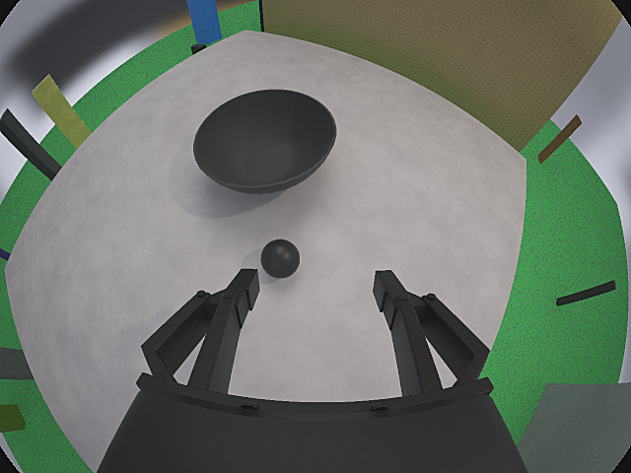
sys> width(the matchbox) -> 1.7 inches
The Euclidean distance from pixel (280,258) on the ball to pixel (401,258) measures 6 inches.
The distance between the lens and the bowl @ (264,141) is 13.2 inches.
